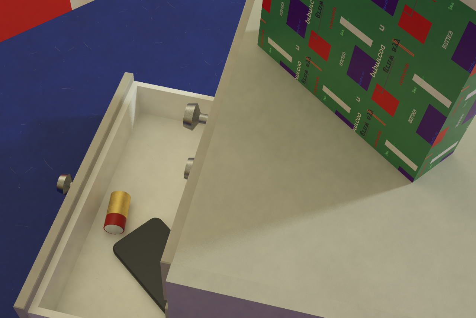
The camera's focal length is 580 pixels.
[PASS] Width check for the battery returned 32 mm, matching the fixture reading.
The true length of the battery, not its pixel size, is 71 mm.
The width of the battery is 32 mm.
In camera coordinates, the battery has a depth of 930 mm.
